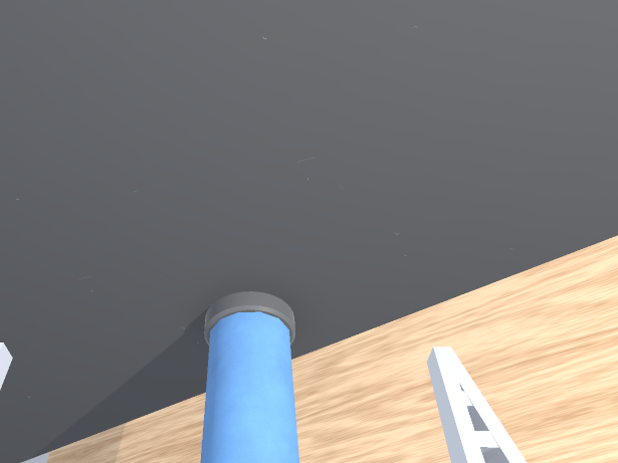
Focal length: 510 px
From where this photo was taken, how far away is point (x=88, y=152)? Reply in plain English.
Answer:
I'd say 36.1 centimetres.
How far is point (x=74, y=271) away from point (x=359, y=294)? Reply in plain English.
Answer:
The distance is about 26.6 centimetres.
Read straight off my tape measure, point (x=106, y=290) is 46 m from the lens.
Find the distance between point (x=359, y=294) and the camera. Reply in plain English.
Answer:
That's 49.6 centimetres.
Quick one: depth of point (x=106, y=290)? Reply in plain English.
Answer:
I think there's been a mix-up: it looks like 46.2 centimetres, not 46 m.
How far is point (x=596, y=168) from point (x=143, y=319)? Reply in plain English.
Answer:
Approximately 41.9 centimetres.
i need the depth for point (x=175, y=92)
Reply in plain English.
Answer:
Somewhere near 33.8 centimetres.
